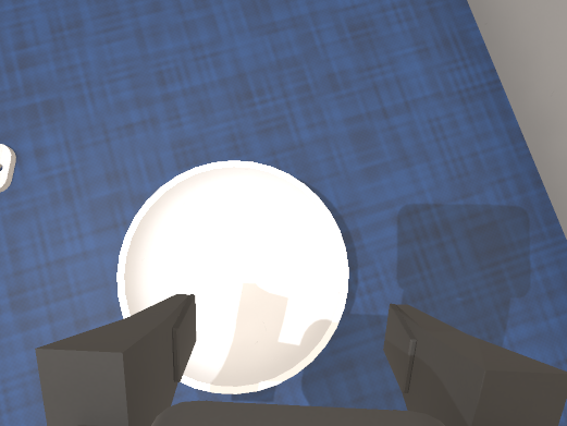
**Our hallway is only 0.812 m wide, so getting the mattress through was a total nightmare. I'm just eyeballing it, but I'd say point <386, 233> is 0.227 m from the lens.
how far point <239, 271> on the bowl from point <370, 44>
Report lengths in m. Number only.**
0.147

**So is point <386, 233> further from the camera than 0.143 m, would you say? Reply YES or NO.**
YES

